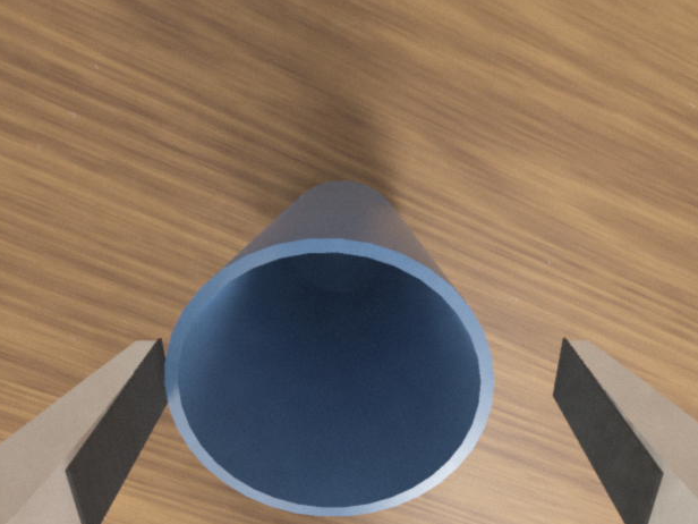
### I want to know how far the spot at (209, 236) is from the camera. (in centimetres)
21.5

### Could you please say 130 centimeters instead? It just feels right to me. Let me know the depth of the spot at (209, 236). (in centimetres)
21.5

